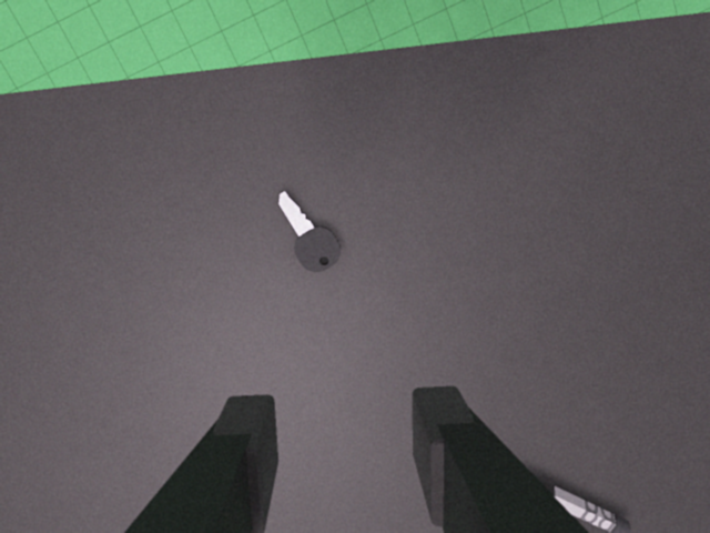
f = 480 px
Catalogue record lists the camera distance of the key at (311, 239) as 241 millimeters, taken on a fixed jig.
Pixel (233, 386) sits 266 millimeters from the camera.
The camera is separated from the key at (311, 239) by 241 millimeters.
